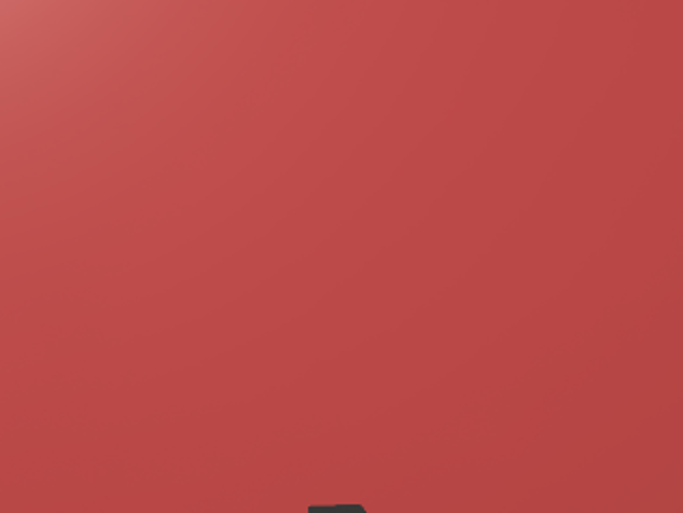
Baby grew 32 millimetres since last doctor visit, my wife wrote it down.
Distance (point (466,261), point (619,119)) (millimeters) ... 35
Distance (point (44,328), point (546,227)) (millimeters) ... 93
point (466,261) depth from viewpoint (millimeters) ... 189
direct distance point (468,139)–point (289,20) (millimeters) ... 37
